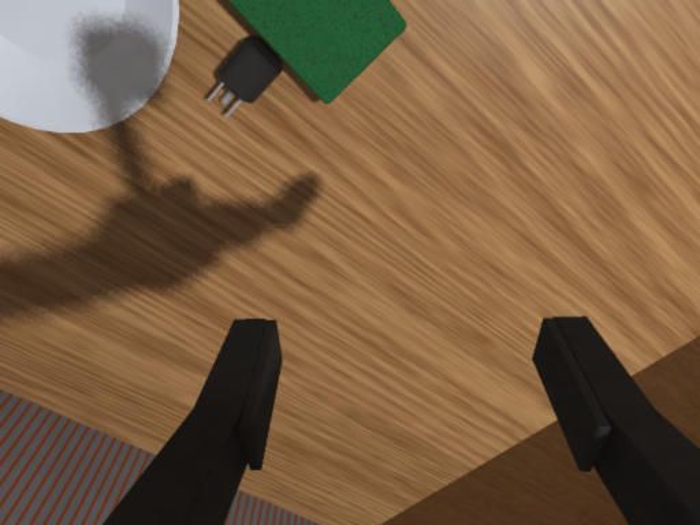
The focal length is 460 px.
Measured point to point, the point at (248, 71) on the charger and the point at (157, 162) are 101 mm apart.
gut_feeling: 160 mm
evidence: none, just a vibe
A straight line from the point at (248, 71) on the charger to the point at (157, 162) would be 101 mm long.
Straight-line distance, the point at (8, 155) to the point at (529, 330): 403 mm.
